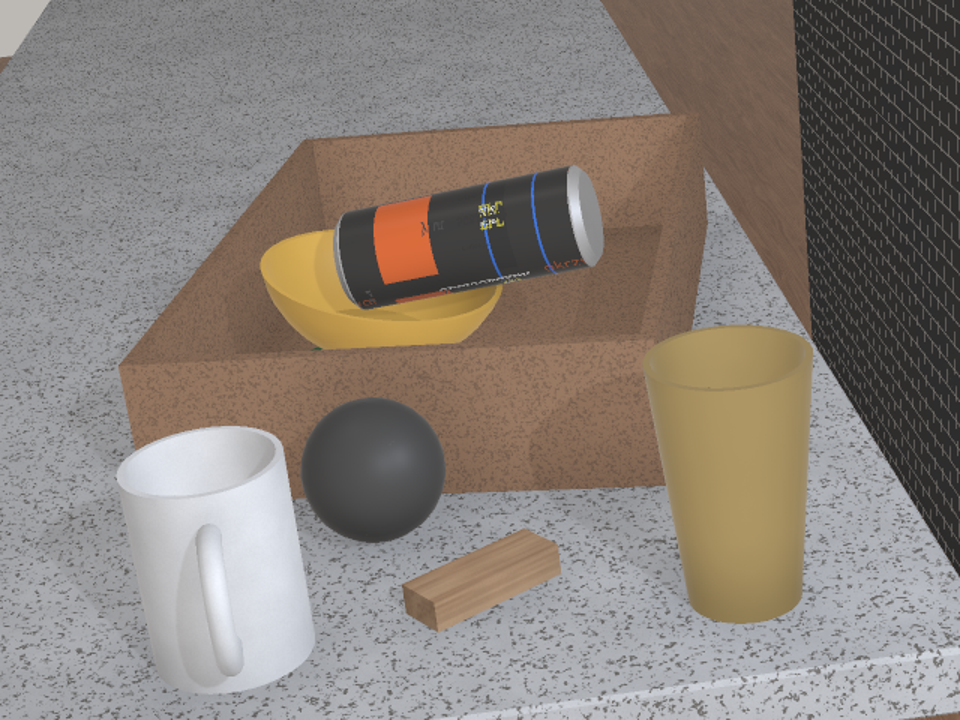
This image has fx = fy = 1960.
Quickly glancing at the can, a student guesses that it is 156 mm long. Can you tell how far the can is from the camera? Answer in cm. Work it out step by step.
True size ≈ 13.8 cm
Edges: (337, 265), (598, 212)
Apparent size = √((598 - 337)² + (265 - 212)²) = 266 px
Depth = focal length · true size / apparent size = 1960 · 13.8 / 266 = 101.7 cm
